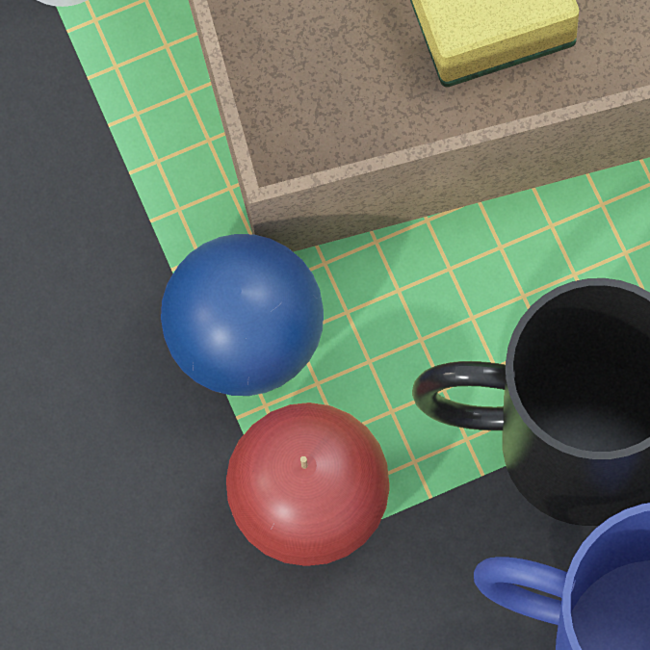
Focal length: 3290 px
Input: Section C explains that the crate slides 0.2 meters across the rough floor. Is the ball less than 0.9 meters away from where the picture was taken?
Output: no
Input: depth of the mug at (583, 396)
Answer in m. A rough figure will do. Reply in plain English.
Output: About 1.4 meters from the camera.
